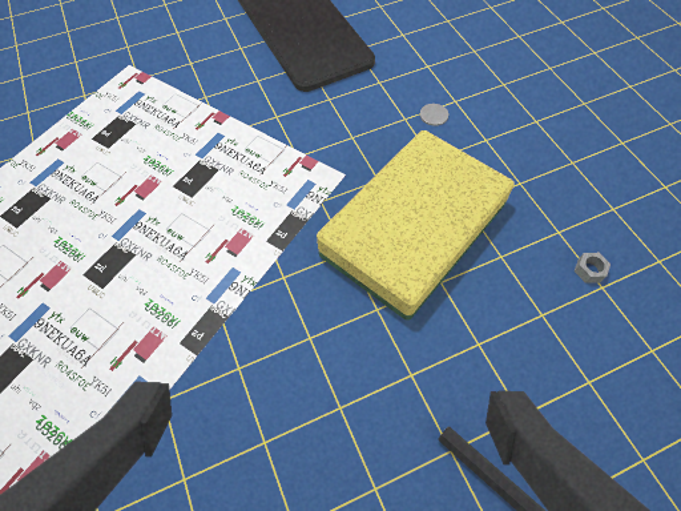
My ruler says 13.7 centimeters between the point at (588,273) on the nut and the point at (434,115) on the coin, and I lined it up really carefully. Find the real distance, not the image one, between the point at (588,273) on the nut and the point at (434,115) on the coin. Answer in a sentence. Between the point at (588,273) on the nut and the point at (434,115) on the coin, the distance is 13.7 centimeters.
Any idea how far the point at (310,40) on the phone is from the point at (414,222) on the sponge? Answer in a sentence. The 3D distance between the point at (310,40) on the phone and the point at (414,222) on the sponge comes to 17.6 centimeters.
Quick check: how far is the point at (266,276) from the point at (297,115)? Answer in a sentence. A straight line from the point at (266,276) to the point at (297,115) would be 11.9 centimeters long.
